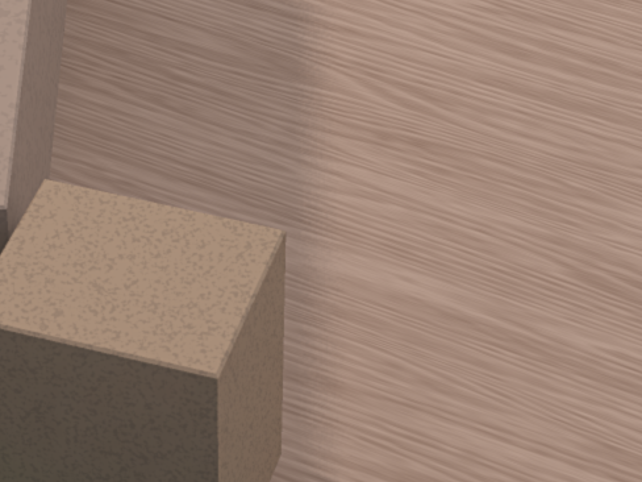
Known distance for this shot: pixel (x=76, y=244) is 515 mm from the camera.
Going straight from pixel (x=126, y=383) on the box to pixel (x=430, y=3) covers 221 mm.
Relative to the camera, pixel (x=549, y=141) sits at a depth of 646 mm.
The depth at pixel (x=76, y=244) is 515 mm.
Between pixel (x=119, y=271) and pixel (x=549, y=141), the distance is 170 mm.
